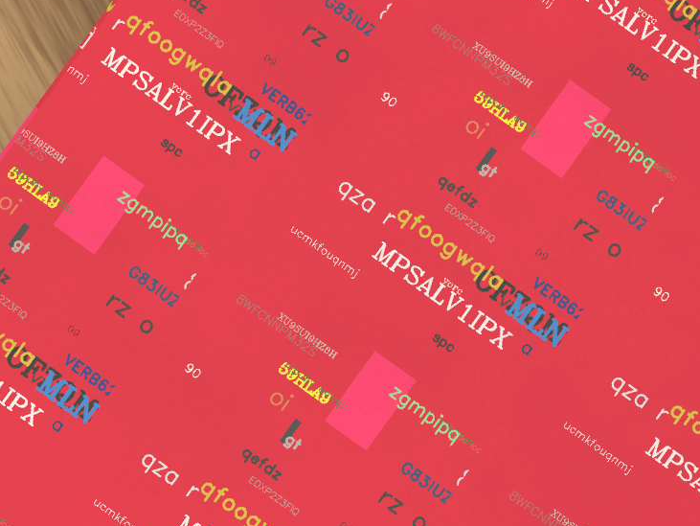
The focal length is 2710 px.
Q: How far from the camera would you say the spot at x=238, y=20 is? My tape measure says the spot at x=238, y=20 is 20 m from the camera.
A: That 20 m doesn't fit this picture. I'd estimate 20.3 in.
